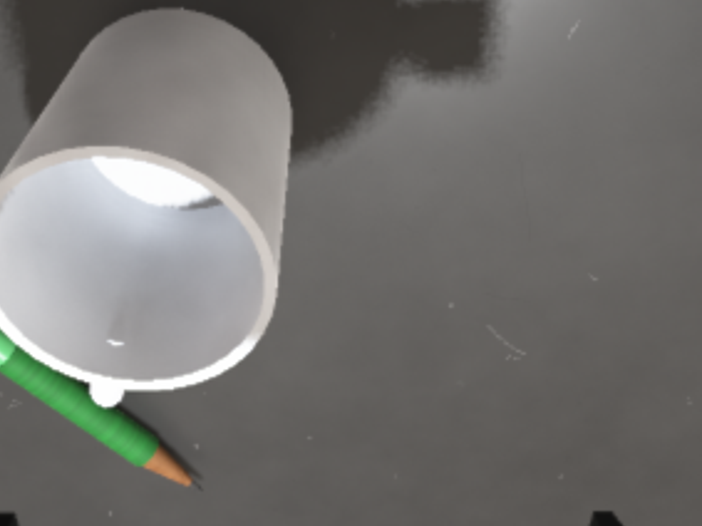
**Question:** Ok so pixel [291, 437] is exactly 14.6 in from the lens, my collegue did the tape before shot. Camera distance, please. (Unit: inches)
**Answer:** Seen from the camera, pixel [291, 437] lies at a depth of 14.6 in.

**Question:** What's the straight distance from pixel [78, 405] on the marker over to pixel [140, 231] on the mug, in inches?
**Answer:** The direct distance between pixel [78, 405] on the marker and pixel [140, 231] on the mug works out to 4 in.

